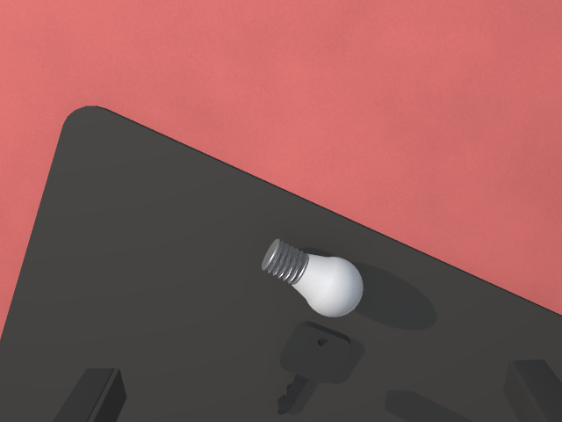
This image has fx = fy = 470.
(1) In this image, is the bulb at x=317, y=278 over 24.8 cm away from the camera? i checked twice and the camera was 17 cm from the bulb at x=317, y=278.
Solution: no
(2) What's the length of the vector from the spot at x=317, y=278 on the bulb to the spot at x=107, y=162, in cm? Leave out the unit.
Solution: 8.9
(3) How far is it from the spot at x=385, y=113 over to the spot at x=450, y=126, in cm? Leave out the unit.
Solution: 2.4
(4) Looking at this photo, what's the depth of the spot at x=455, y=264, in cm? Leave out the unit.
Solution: 19
